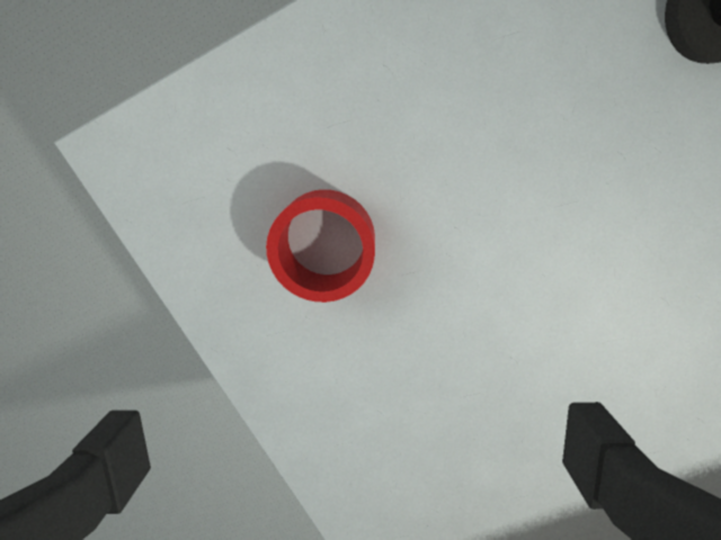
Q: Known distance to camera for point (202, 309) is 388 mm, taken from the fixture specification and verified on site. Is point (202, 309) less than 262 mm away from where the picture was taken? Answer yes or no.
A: no
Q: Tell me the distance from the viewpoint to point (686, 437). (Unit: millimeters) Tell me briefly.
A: That's 414 mm.
